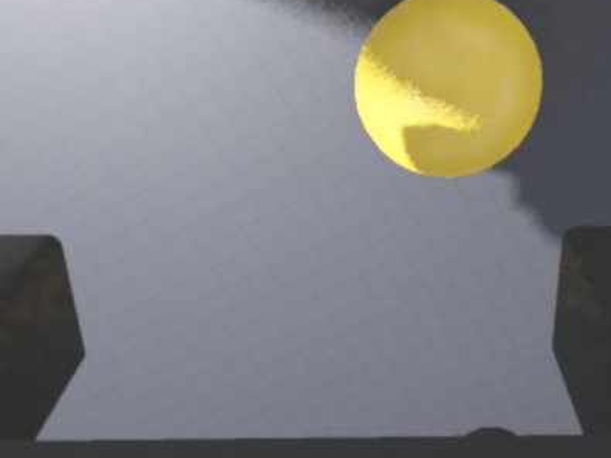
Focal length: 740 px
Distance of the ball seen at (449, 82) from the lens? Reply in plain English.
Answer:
The range from the camera to the ball seen at (449, 82) is 19.6 centimeters.
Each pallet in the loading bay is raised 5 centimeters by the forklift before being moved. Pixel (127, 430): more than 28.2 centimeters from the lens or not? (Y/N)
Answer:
Y
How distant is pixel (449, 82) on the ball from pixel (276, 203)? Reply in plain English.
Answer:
The segment joining pixel (449, 82) on the ball and pixel (276, 203) has a length of 10.2 centimeters.
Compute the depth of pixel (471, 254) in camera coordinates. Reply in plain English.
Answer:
The camera is separated from pixel (471, 254) by 28.3 centimeters.
